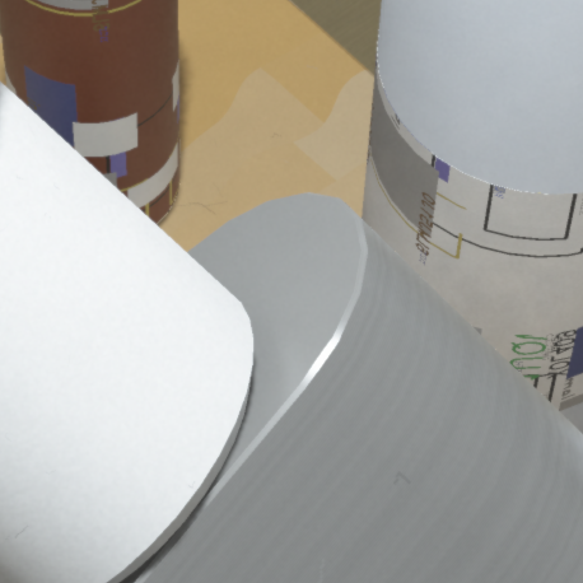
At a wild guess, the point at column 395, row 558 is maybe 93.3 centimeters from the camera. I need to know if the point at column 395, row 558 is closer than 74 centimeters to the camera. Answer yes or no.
yes
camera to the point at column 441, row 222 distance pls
approximately 69.6 centimeters
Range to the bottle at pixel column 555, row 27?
approximately 61.3 centimeters
